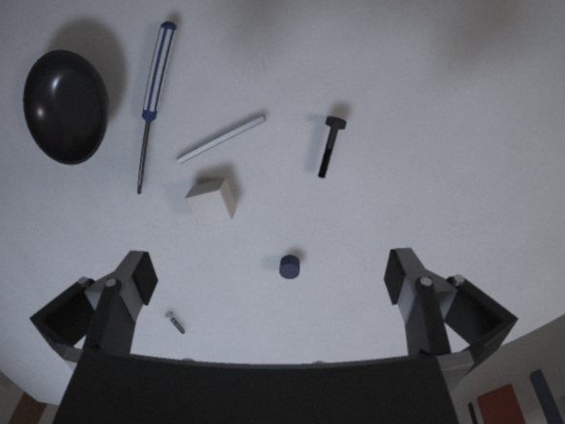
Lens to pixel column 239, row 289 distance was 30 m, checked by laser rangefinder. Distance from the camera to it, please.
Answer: About 30.3 centimetres, going by the photo. Is 30 m a typo?
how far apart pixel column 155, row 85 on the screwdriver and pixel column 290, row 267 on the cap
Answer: 18.1 centimetres
